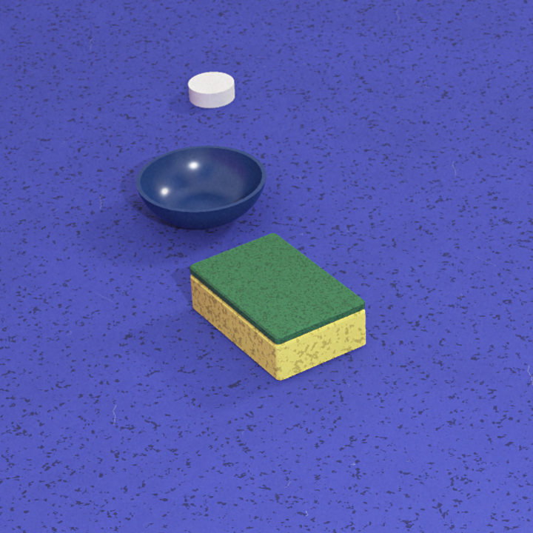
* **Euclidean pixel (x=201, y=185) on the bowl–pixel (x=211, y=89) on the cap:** 0.13 m
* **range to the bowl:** 1.4 m
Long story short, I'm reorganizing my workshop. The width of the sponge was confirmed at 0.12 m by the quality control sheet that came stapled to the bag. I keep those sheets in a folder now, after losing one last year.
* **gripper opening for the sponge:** 0.12 m
